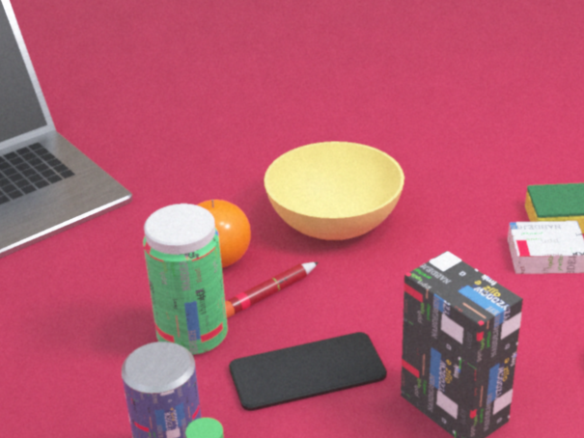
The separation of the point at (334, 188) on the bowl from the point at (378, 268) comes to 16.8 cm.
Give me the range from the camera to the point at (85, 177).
about 146.8 cm

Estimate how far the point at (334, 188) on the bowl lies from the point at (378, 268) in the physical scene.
16.8 cm

